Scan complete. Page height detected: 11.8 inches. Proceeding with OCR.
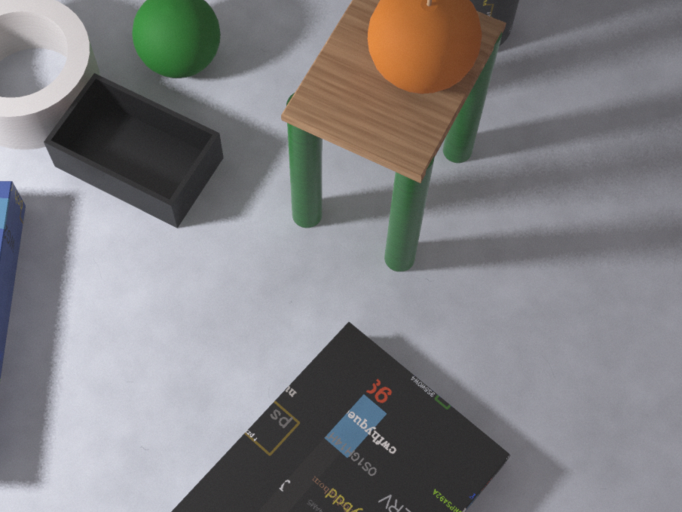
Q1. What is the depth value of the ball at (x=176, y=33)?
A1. 31.9 inches

